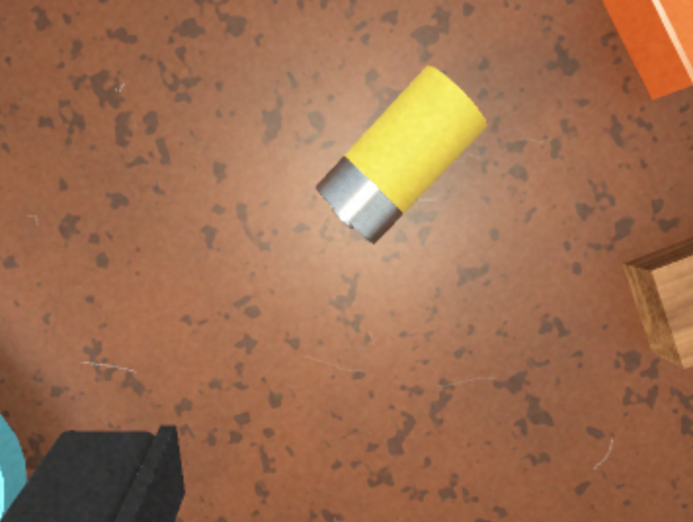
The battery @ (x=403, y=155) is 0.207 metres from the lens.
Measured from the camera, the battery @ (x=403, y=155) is 0.207 metres away.
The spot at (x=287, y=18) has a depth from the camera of 0.23 metres.
